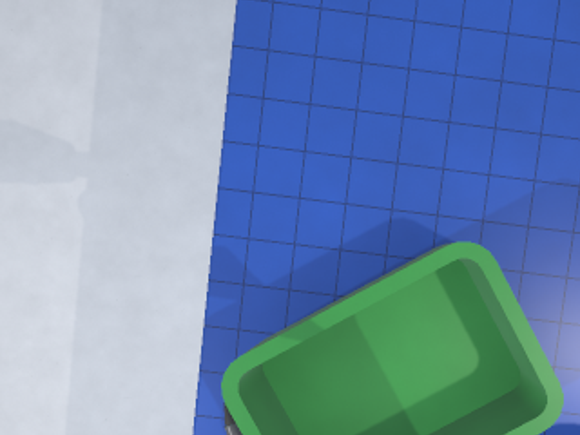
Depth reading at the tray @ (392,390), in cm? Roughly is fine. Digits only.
25
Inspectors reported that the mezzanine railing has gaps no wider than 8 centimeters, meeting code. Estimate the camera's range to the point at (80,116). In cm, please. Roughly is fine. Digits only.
104
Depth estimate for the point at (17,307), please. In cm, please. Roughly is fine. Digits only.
103
